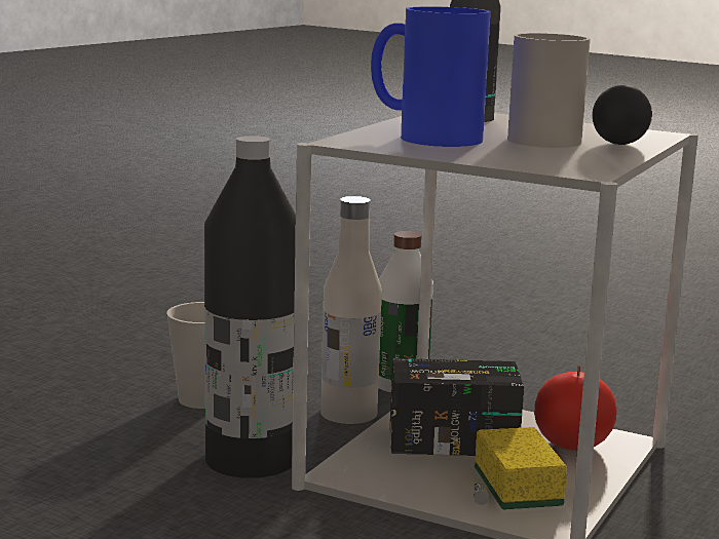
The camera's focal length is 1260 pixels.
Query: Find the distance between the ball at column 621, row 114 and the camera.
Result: 1082 mm
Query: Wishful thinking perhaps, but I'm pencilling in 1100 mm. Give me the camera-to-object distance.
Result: 1082 mm
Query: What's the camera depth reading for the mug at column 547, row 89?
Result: 1074 mm
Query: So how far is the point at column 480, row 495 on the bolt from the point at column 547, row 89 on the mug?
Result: 360 mm
